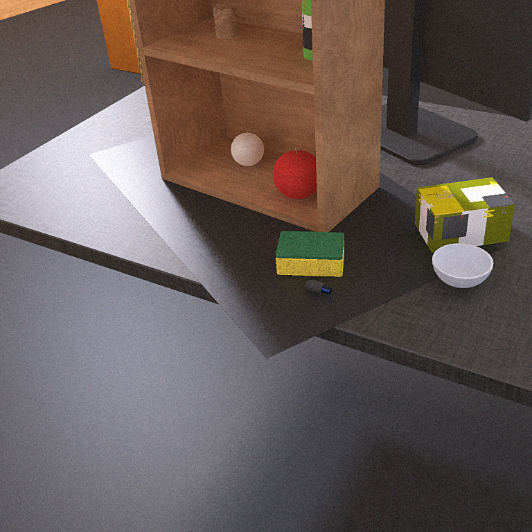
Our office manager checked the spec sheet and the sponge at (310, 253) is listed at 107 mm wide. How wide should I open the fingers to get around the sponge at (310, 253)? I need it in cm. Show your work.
Real size ≈ 10.7 cm (given)
There's nothing to calculate: the width is 10.7 cm.
